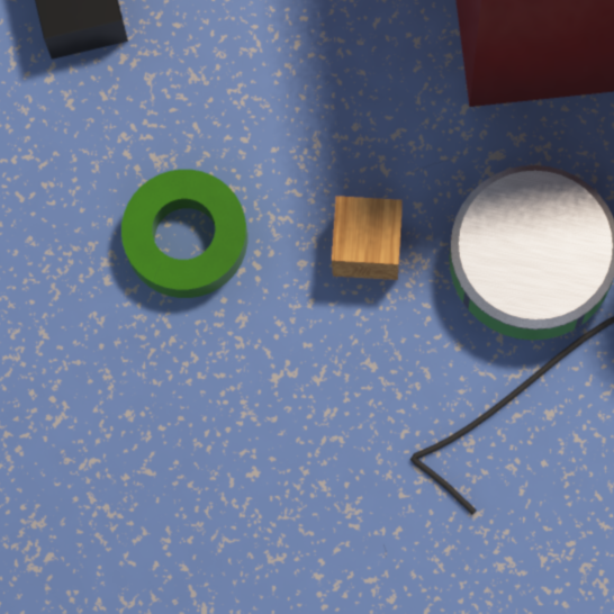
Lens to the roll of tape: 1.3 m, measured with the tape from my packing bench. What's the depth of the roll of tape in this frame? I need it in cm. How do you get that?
Depth: about 130.0 cm (as stated)
Answer: 130.0 cm
